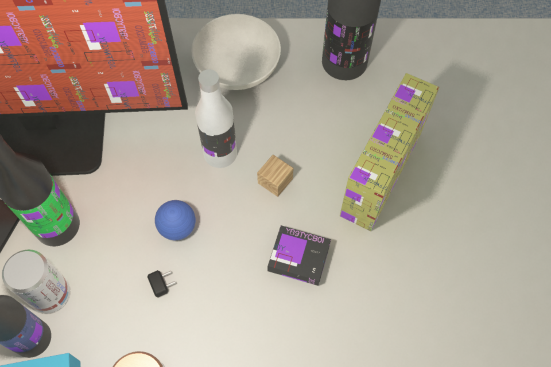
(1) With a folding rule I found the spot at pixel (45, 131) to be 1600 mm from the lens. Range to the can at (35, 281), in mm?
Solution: 1275 mm.
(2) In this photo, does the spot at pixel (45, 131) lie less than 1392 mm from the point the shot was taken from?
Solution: No.
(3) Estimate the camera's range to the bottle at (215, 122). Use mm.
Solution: 1393 mm.
